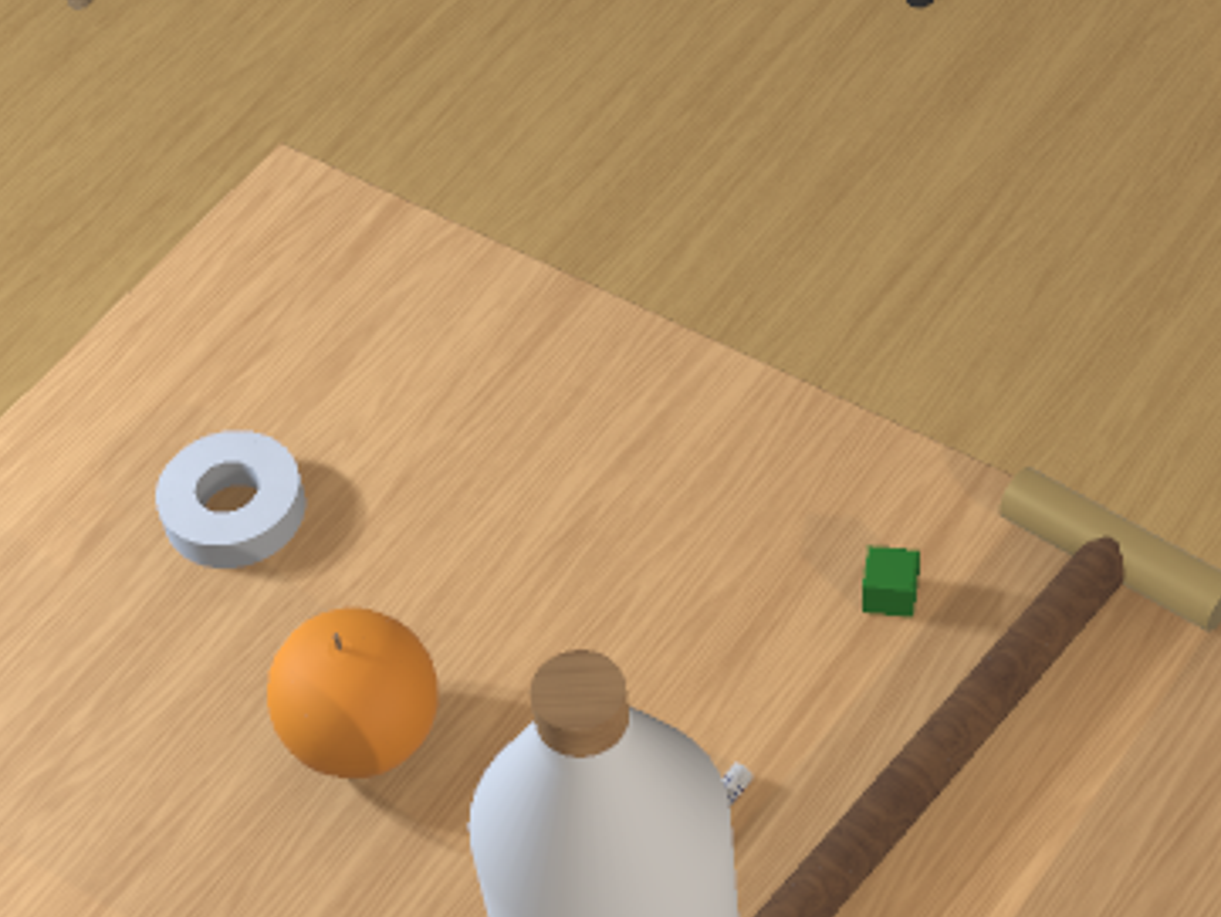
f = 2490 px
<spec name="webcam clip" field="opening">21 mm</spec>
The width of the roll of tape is 71 mm.
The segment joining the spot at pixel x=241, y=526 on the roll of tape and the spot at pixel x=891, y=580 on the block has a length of 312 mm.
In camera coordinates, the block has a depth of 1132 mm.
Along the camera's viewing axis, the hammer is 1088 mm out.
